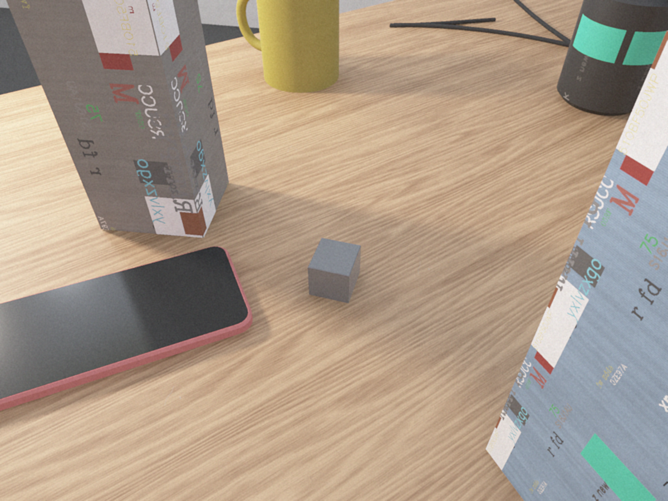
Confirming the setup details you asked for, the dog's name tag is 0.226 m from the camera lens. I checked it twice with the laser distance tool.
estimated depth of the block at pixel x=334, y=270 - 0.304 m
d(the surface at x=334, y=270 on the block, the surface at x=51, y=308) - 0.168 m
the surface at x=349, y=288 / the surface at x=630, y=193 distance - 0.192 m
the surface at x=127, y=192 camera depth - 0.341 m
